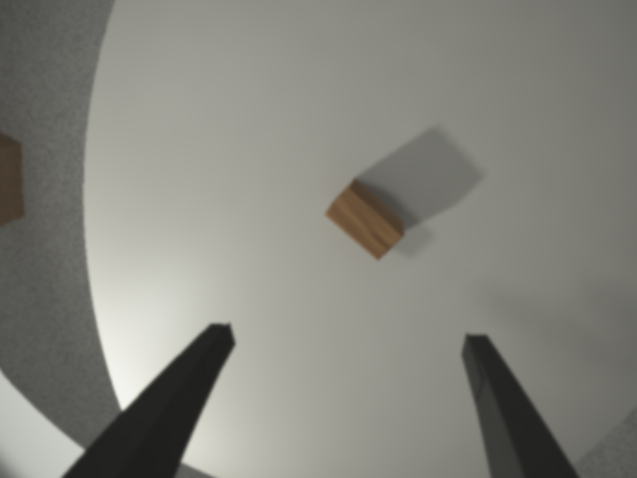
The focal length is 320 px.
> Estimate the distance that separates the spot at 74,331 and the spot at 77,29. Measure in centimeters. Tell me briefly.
Straight line: 167.4 centimeters.
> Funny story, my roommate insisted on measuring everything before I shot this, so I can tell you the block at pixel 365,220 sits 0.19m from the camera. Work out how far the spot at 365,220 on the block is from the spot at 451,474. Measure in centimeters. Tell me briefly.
I get 39.6 centimeters.
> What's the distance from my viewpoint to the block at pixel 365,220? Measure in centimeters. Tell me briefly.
The answer is 19 centimeters.
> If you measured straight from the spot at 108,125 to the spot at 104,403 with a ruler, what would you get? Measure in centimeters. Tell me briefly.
I get 260.3 centimeters.
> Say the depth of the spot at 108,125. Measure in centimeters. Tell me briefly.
23.9 centimeters from the camera.
